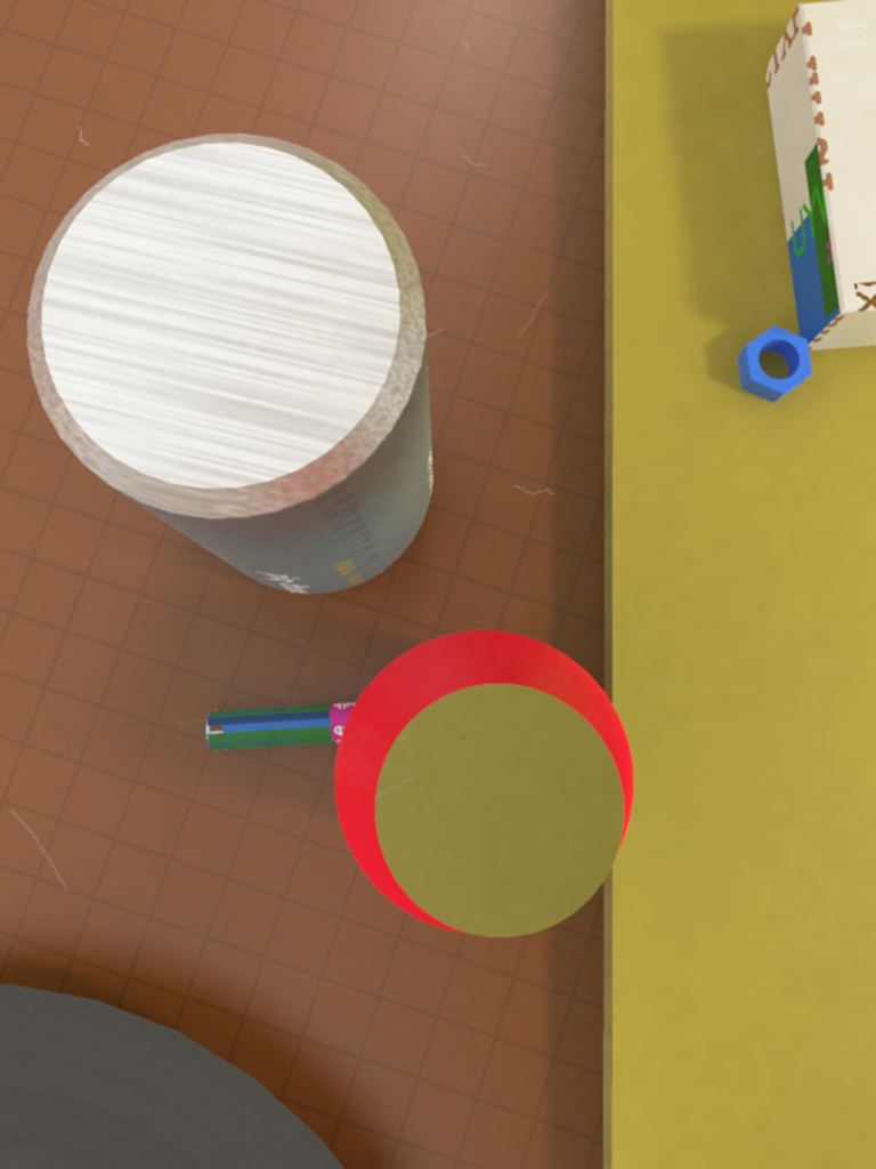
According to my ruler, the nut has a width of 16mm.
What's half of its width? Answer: 8mm
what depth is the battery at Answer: 213mm
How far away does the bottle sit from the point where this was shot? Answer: 98mm
